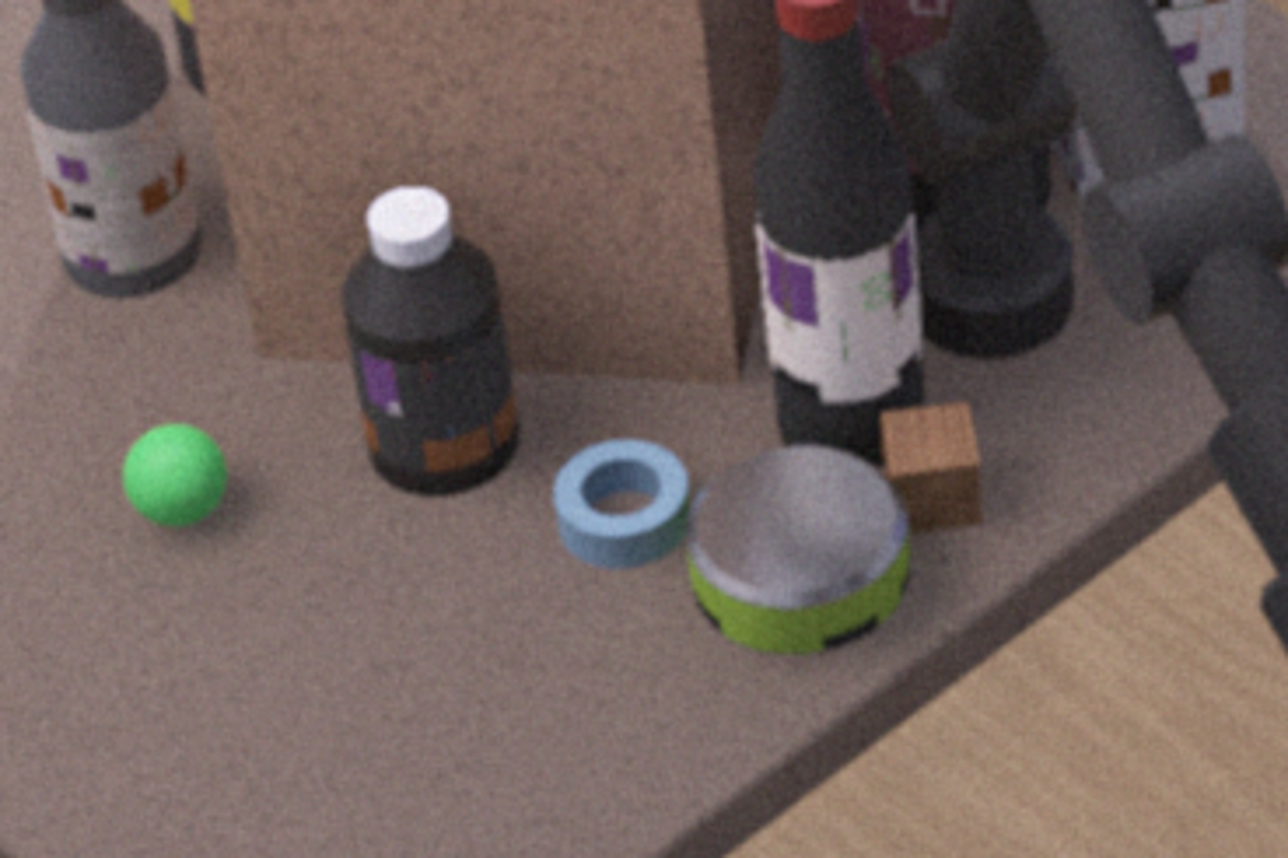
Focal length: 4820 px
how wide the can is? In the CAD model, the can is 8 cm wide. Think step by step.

Actual span = 8.0 cm (given)
Answer: 8.0 cm
